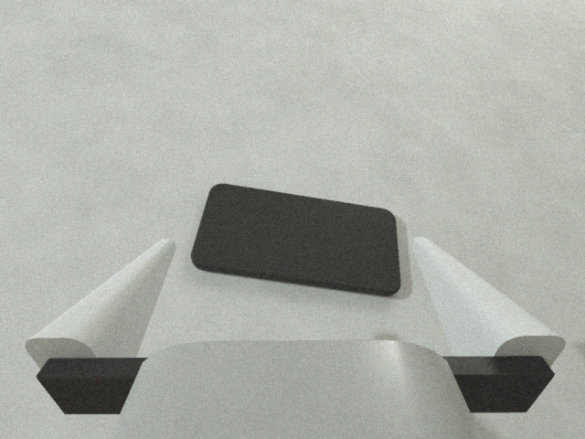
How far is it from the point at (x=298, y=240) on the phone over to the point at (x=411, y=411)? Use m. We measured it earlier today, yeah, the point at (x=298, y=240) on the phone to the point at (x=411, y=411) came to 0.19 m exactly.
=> 0.19 m
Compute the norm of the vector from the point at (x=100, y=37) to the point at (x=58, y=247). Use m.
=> approx. 0.267 m
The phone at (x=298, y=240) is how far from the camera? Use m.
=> approx. 0.25 m
